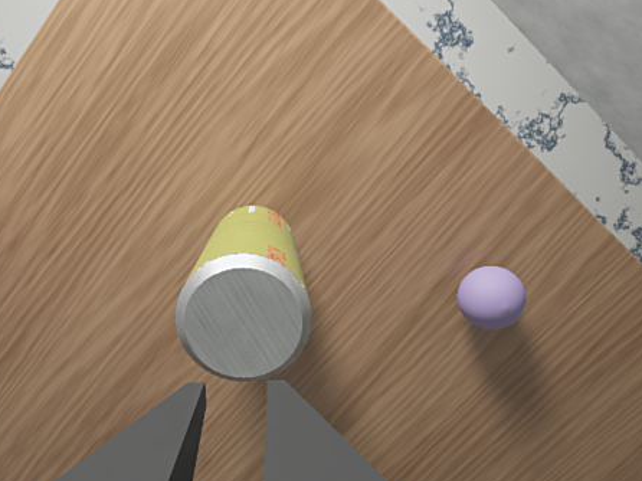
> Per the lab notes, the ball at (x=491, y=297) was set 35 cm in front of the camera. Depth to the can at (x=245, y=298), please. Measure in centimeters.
approximately 21.1 cm
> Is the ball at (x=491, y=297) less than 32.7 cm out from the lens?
no
